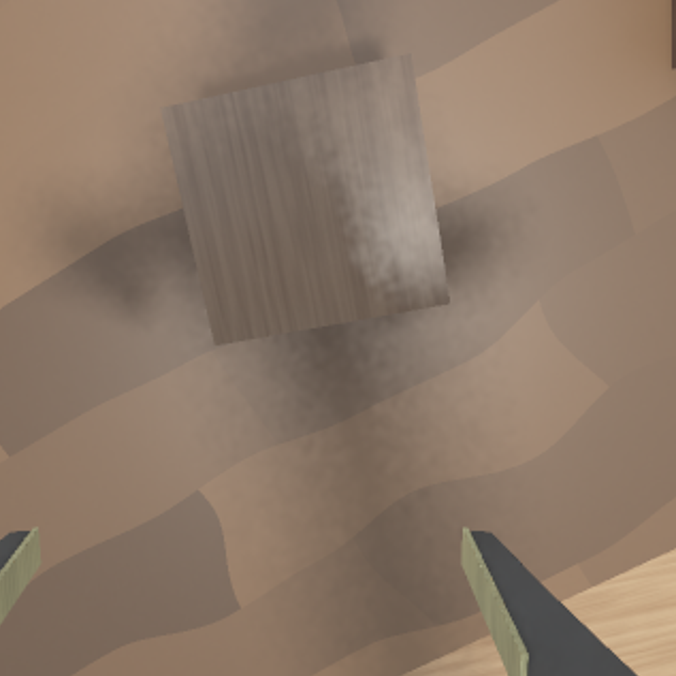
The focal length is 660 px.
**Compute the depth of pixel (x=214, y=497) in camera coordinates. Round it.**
0.24 metres

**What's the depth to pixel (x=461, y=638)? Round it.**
0.26 metres

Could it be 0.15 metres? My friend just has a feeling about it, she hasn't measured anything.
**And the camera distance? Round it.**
0.26 metres

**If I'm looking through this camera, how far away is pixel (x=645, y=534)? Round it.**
0.25 metres

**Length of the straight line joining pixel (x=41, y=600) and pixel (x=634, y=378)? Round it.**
0.23 metres

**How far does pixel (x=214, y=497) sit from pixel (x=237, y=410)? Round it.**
0.03 metres

